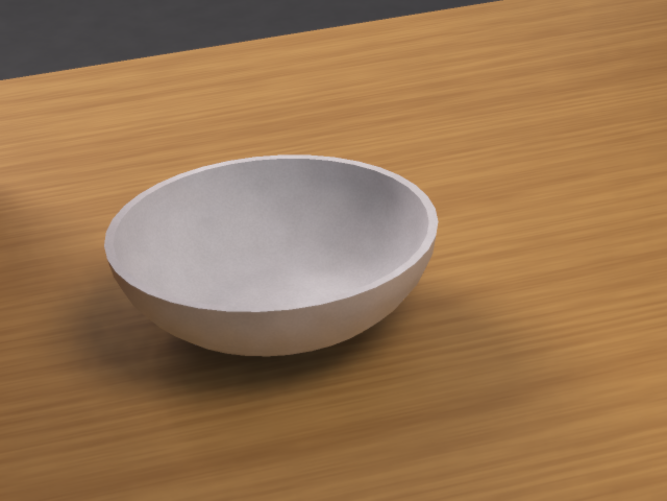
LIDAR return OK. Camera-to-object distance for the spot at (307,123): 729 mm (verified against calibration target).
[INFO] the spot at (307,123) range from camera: 729 mm
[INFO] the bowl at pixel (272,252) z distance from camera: 619 mm
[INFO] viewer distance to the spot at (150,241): 602 mm
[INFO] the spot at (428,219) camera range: 575 mm
